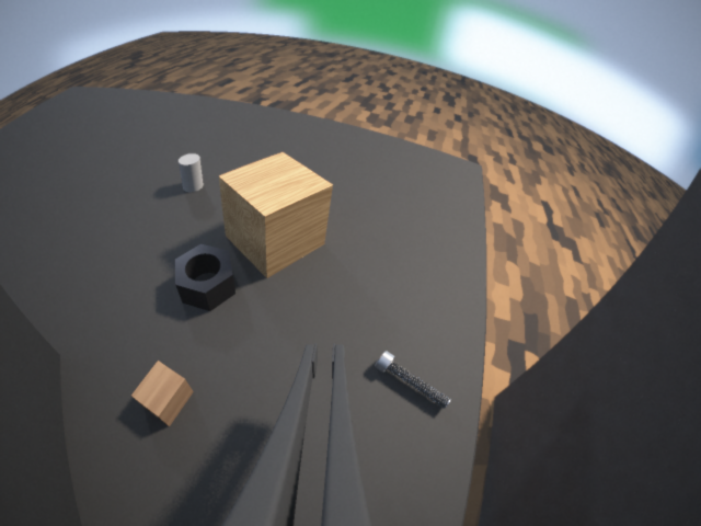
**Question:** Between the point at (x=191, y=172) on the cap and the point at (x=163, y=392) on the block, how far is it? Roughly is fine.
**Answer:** 20 centimeters.

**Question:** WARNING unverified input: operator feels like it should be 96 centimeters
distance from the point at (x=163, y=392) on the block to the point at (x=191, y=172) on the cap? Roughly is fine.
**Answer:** 20 centimeters.

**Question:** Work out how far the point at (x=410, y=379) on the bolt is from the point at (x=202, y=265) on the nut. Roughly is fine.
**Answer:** 16 centimeters.

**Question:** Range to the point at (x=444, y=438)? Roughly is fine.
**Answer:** 17 centimeters.

